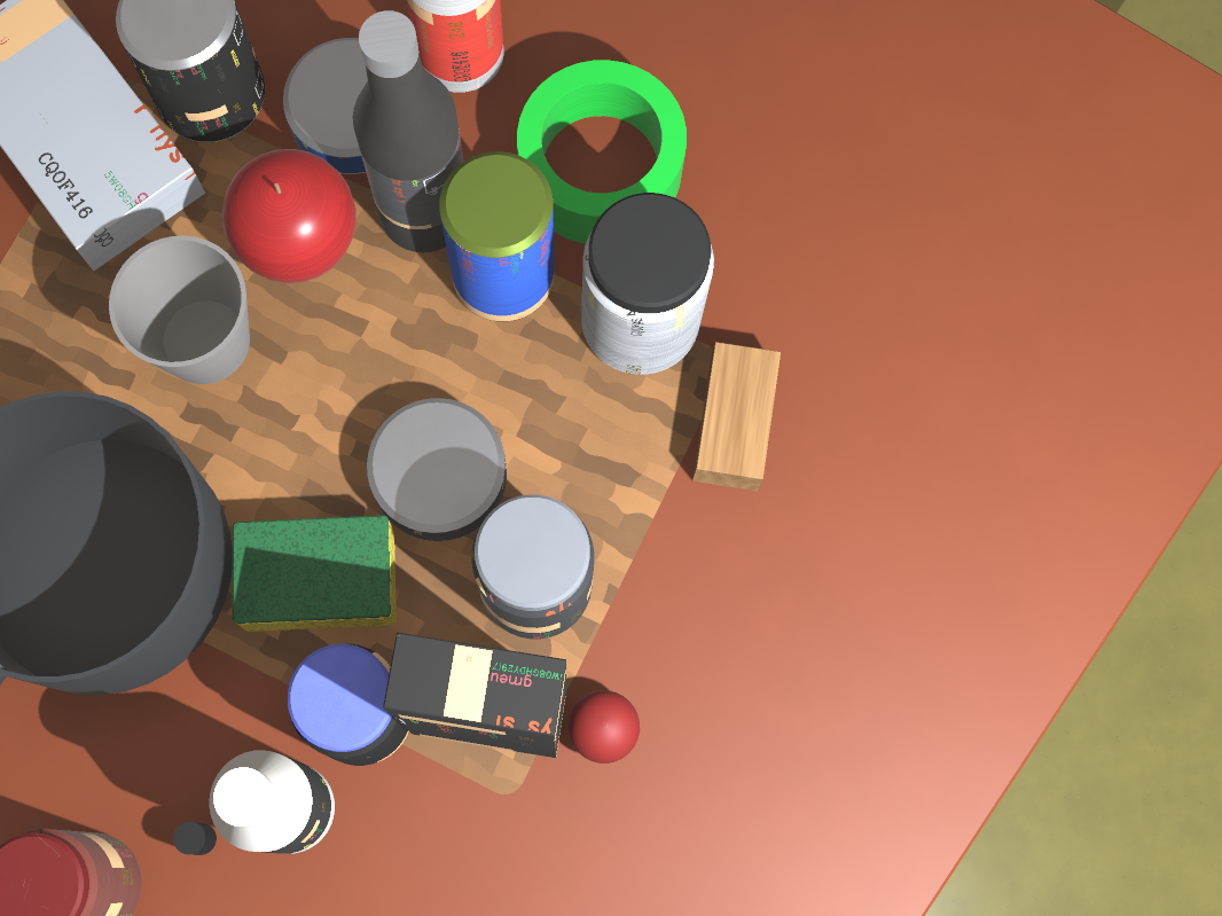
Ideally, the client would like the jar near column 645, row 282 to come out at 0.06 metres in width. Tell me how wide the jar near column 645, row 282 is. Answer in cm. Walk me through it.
Depth ≈ 93.9 cm
Endpoints: (582, 273), (707, 293)
Span in pixels = √((707 − 582)² + (293 − 273)²) = 127 px
Focal length ≈ 1640 px
True span = depth × span in pixels / focal length = 93.9 × 127 / 1640 = 7.3 cm
